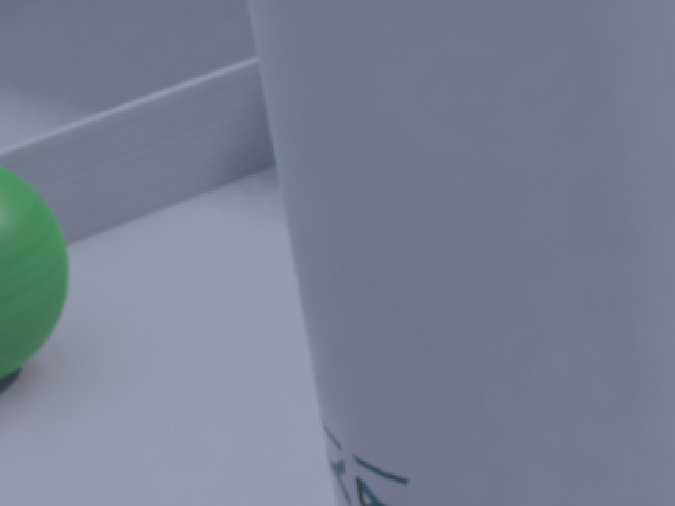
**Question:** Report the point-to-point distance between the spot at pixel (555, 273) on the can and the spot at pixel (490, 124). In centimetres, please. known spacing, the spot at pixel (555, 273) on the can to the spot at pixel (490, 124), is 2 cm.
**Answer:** 2 cm

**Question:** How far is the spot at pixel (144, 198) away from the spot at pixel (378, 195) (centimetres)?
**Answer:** 23.5 cm

